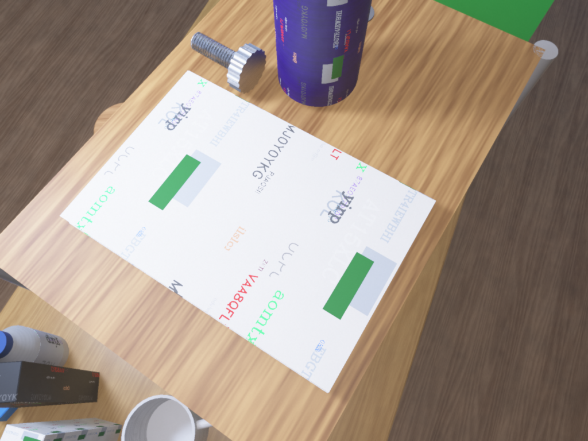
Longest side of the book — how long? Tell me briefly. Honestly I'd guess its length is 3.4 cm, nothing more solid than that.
22.5 cm.
